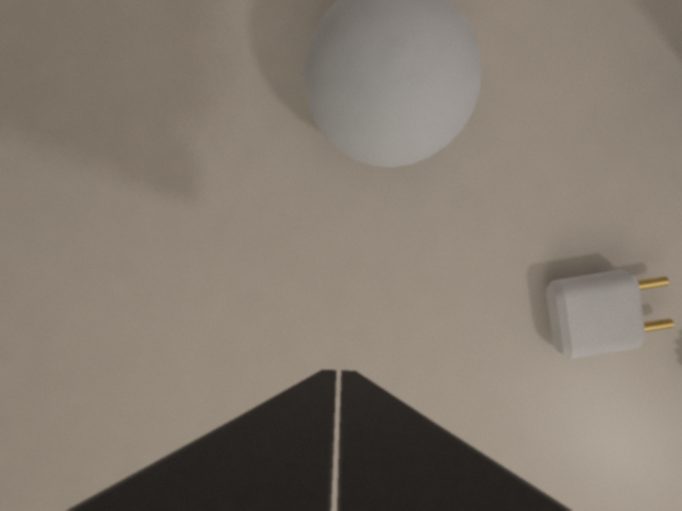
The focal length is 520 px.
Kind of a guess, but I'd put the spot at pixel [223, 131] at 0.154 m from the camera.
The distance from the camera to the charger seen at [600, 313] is 0.218 m.
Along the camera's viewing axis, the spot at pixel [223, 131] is 0.233 m out.
